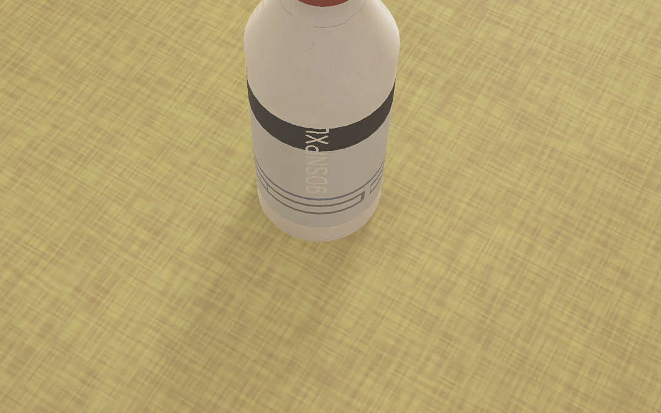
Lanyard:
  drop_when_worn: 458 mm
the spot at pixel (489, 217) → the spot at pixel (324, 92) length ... 145 mm
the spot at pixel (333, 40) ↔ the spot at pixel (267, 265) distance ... 142 mm
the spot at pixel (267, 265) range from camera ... 455 mm
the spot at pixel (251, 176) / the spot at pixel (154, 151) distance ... 51 mm
